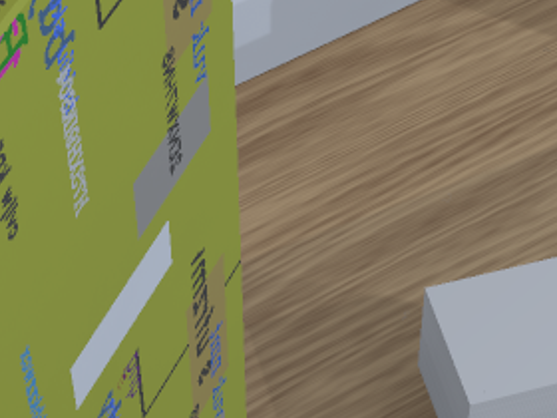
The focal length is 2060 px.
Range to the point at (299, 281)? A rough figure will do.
Looks like 60 cm.
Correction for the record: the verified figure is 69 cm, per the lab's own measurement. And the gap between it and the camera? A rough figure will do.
According to the information above, 69 cm.
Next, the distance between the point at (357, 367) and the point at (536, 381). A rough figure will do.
It comes to 8 cm.
